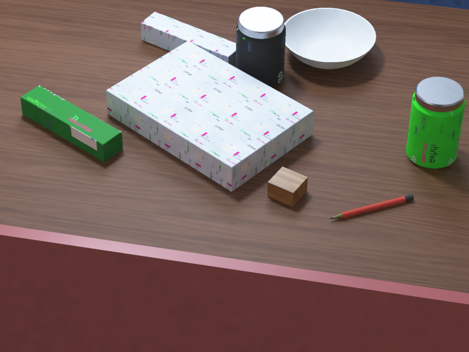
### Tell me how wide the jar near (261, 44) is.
Approximately 0.08 meters.

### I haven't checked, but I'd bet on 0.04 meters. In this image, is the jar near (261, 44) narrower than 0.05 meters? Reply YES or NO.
NO

